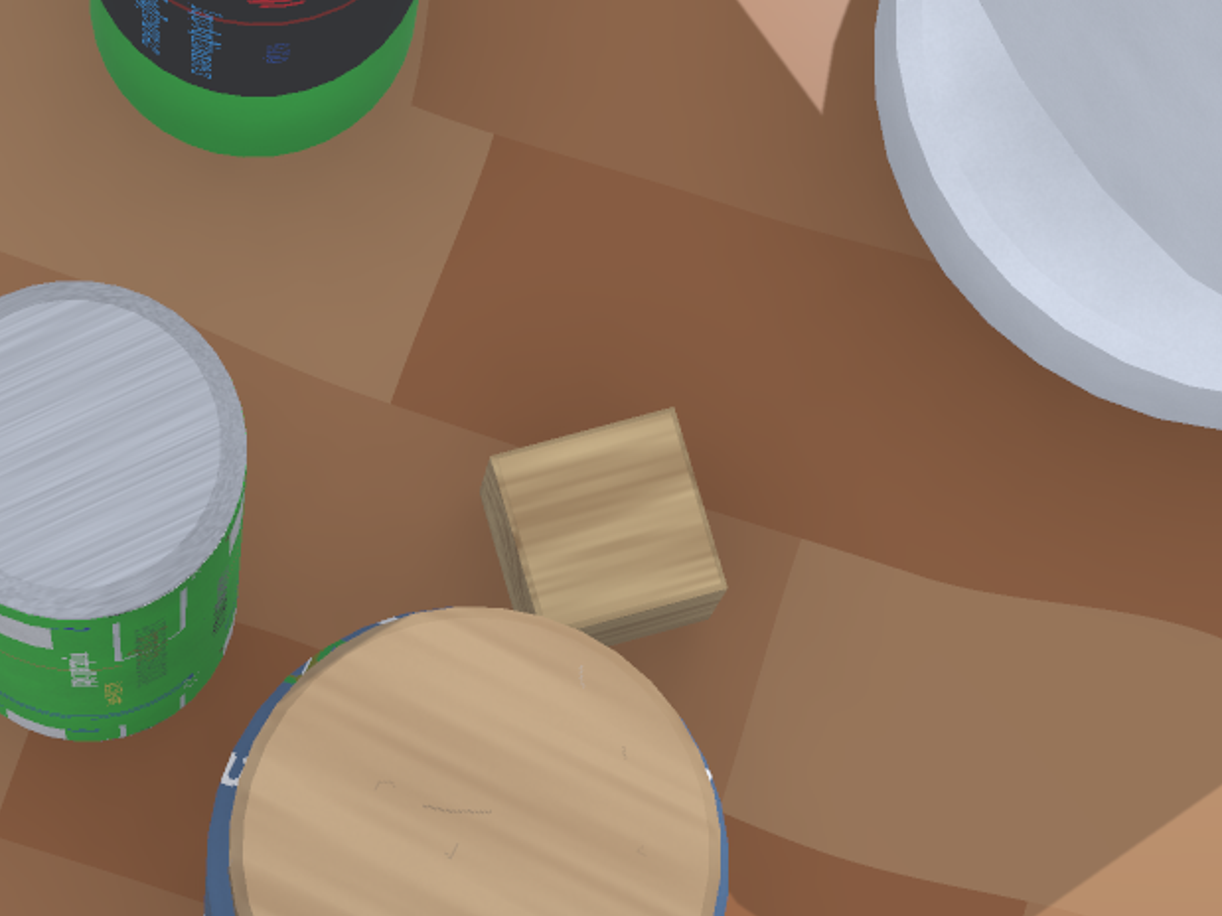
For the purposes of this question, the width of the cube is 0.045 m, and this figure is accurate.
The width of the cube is 0.045 m.
